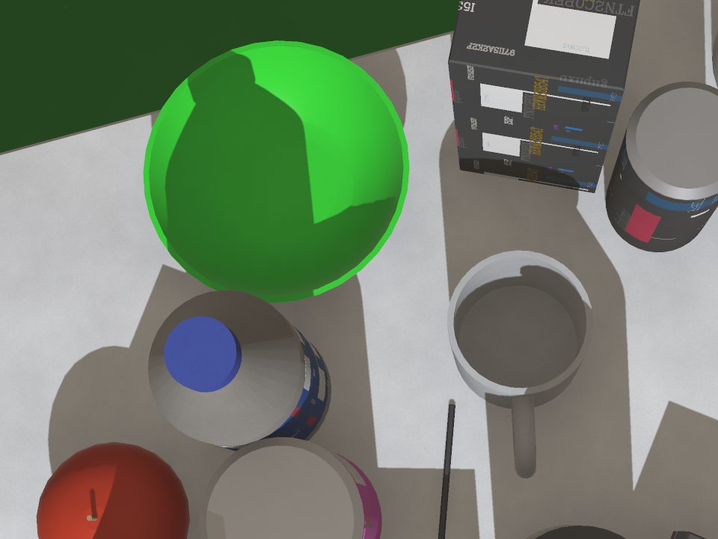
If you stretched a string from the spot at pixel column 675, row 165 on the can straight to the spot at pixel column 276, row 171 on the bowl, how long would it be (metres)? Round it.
0.24 meters
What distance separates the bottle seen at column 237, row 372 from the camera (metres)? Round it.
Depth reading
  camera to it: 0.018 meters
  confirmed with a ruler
It looks closer to 0.61 meters, so I'd double-check that 0.018 meters.
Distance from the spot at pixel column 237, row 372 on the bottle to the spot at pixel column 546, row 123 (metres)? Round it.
0.18 meters
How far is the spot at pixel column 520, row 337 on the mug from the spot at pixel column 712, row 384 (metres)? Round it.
0.1 meters
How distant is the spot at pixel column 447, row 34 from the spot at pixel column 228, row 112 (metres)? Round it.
0.13 meters
